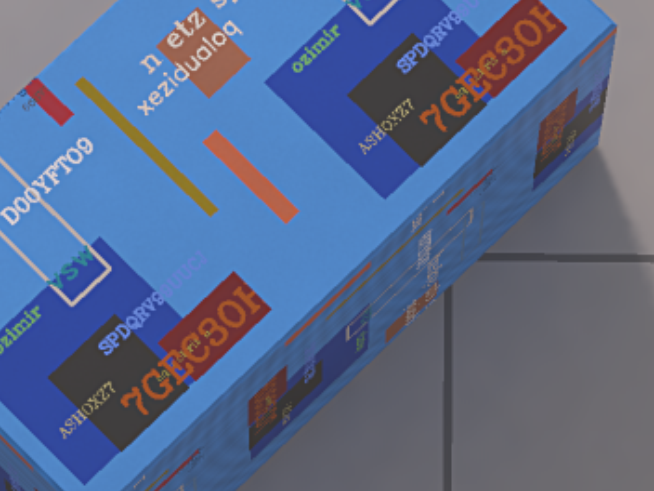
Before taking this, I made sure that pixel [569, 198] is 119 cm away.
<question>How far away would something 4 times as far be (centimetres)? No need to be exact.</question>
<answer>476</answer>
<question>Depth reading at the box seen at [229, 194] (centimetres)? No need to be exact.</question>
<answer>111</answer>
